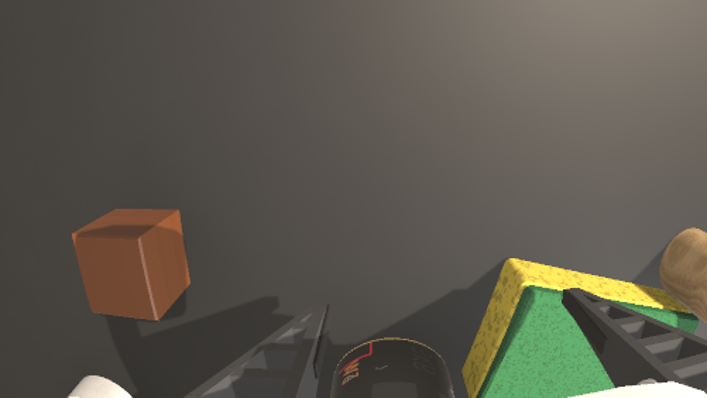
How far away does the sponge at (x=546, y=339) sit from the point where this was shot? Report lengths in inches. 5.2
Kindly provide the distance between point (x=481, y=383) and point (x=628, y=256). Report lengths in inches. 3.4
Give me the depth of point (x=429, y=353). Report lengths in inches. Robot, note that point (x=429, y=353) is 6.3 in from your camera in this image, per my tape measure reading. 6.3
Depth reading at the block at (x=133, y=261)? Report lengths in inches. 5.1
